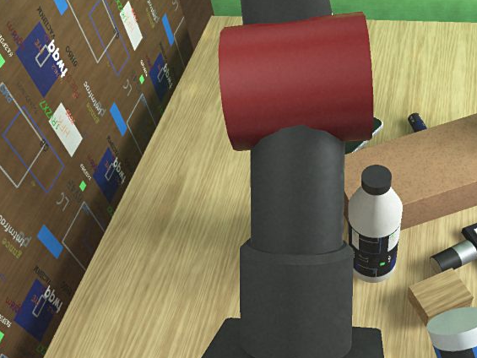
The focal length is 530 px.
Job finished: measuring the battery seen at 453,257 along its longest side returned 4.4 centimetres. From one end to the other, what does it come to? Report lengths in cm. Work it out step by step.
Physical span = 4.4 cm (from the question)
Answer: 4.4 cm
